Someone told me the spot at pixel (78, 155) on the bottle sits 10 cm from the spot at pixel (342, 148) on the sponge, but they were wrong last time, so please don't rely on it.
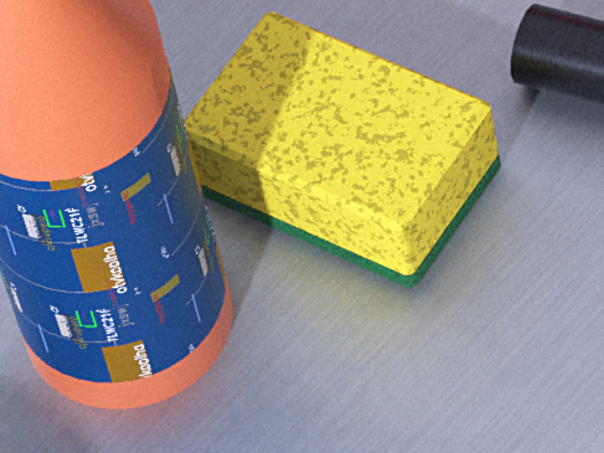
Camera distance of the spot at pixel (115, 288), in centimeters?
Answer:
134
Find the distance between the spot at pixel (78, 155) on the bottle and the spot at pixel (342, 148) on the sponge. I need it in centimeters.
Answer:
13
